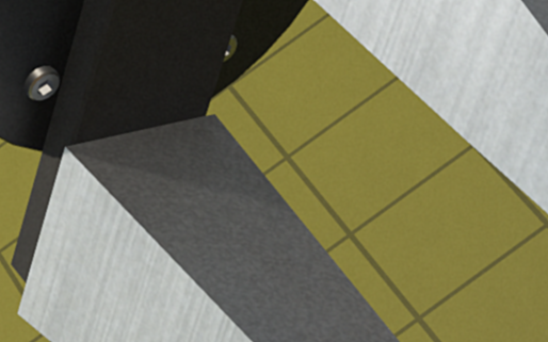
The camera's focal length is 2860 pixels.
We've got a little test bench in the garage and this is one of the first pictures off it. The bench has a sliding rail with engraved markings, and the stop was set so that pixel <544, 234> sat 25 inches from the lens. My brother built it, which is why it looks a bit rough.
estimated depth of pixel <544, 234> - 25 inches
